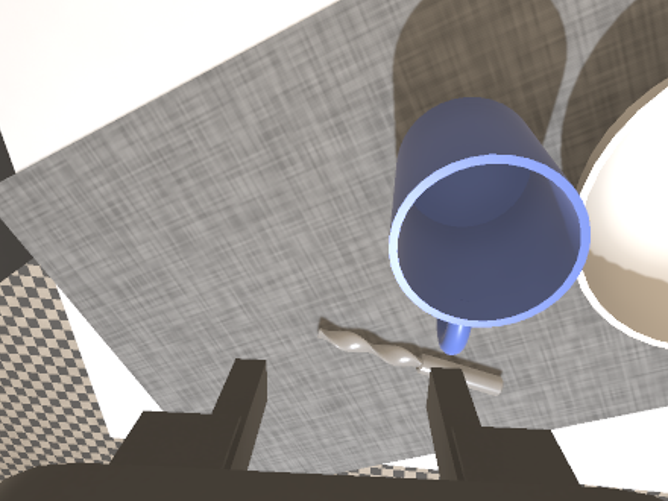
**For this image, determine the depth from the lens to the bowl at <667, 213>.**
23.3cm

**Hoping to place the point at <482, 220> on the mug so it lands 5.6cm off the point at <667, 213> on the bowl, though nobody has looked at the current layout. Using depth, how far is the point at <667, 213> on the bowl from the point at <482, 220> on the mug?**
8.6cm

